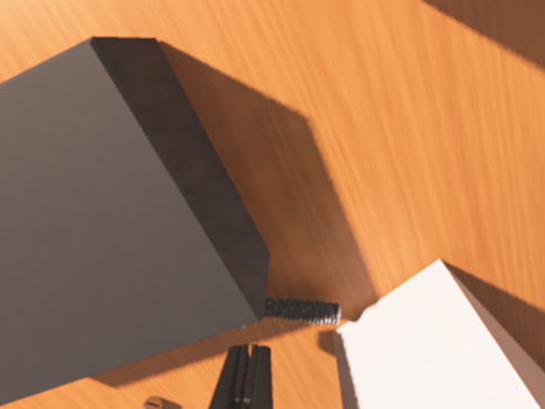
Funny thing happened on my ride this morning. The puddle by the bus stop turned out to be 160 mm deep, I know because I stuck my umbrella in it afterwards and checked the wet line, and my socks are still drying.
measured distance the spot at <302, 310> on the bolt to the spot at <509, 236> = 72 mm
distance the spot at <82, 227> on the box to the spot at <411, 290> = 96 mm
